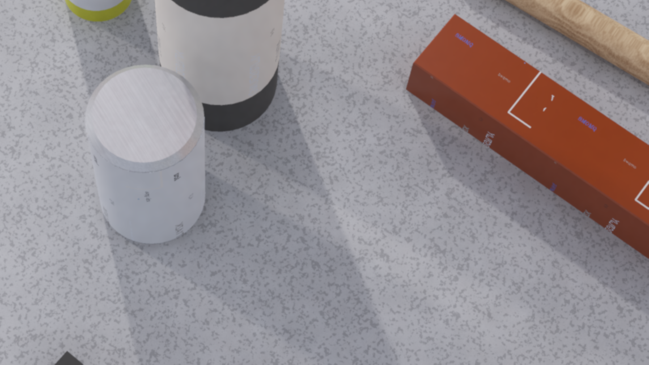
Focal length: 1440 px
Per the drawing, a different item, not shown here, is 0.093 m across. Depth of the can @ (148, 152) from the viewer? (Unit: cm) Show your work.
Physical size ≈ 6.3 cm
Edges: (92, 159), (204, 149)
Size in the image = √((204 − 92)² + (159 − 149)²) = 112 px
Depth = focal length × physical size / size in the image = 1440 × 6.3 / 112 = 81.0 cm
